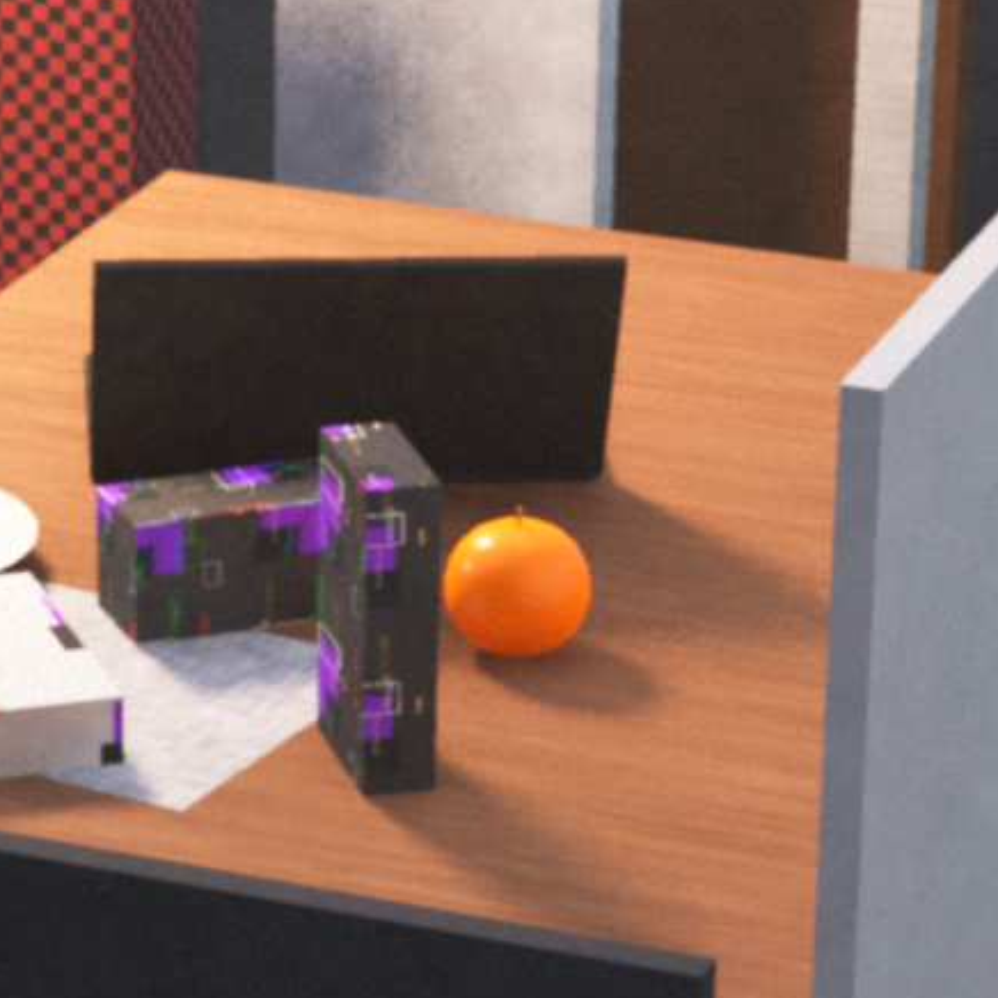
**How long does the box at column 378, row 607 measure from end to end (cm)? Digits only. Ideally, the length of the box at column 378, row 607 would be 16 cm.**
19

